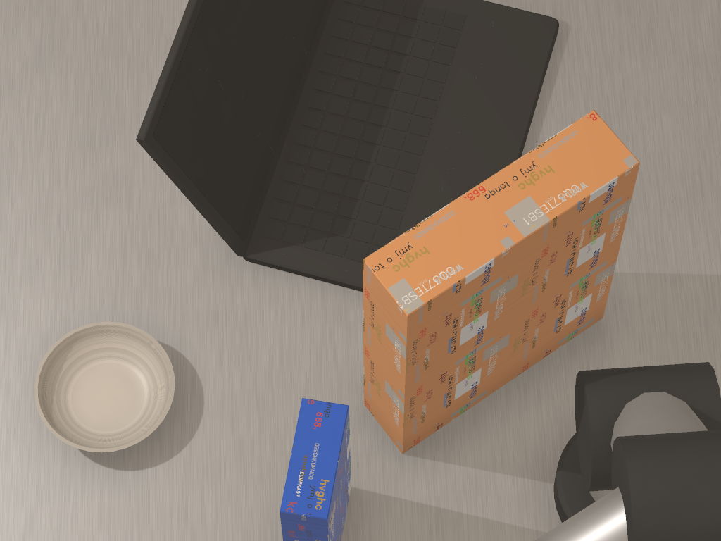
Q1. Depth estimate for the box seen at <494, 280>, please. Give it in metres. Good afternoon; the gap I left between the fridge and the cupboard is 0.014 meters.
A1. The z-distance from the camera to the box seen at <494, 280> is 1.61 meters.

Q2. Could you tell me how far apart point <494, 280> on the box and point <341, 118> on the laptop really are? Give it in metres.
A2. Going straight from point <494, 280> on the box to point <341, 118> on the laptop covers 0.37 meters.

